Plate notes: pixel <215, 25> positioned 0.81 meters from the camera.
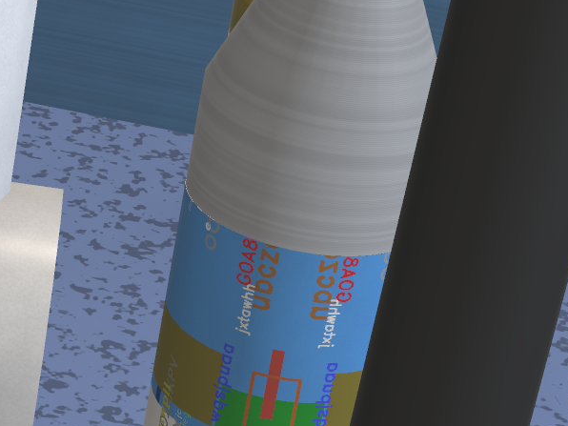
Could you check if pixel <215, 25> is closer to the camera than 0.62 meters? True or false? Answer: False
